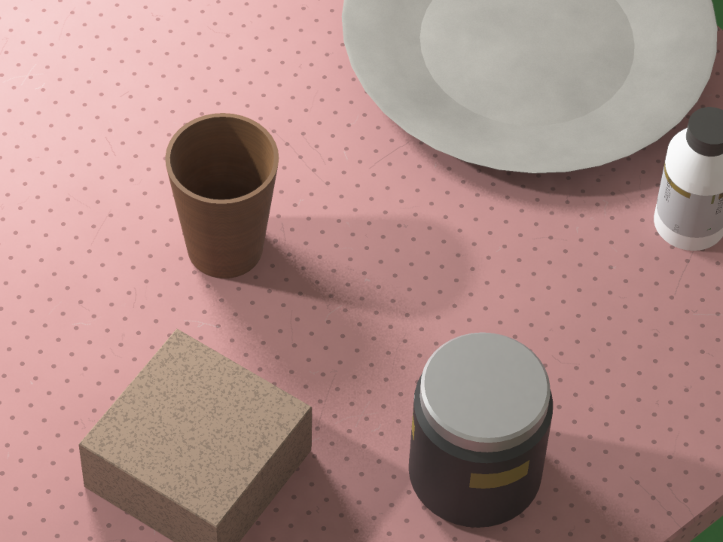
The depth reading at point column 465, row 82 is 1.7 m.
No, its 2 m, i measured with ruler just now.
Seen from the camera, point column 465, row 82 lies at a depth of 2 m.
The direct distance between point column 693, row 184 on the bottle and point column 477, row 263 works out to 0.2 m.
